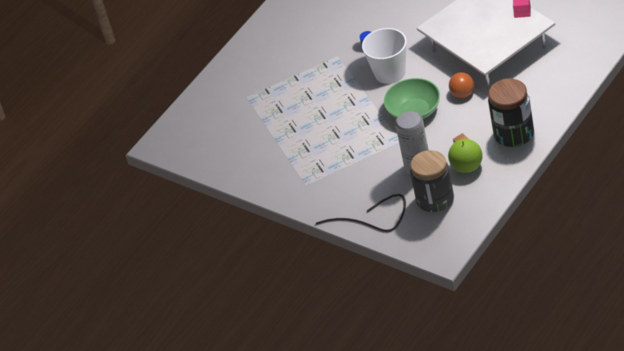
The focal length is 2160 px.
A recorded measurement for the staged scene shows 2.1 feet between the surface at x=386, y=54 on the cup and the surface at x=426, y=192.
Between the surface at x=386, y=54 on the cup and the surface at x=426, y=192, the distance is 2.1 feet.
